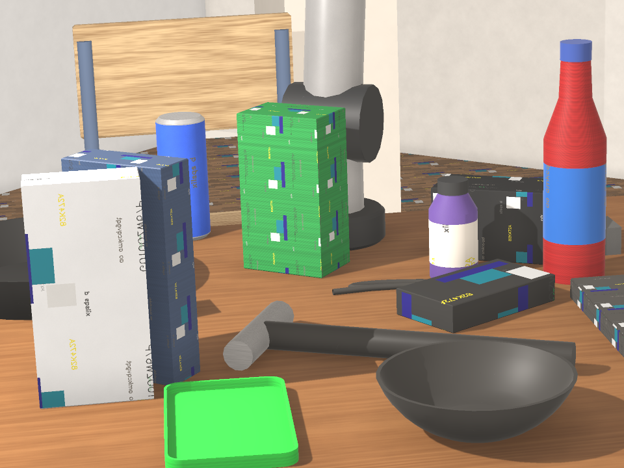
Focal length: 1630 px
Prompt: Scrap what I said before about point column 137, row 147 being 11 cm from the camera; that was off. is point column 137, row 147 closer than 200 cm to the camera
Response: Nope.

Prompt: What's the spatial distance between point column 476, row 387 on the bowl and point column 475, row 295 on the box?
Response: 19 cm.

